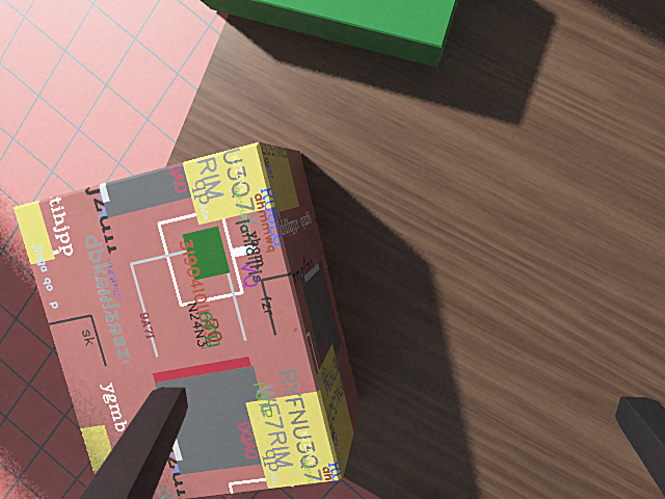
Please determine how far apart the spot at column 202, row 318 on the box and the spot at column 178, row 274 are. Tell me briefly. Roughly 0.5in in a straight line.
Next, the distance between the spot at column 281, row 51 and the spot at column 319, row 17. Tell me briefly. Close to 1.2in.
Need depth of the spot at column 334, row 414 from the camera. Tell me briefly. About 5.4in.
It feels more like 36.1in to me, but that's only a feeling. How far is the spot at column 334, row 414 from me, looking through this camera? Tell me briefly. About 5.4in.
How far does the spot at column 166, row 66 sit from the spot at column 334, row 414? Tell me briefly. approx 5in
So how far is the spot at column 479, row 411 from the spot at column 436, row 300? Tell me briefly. I'd say 1.6in.
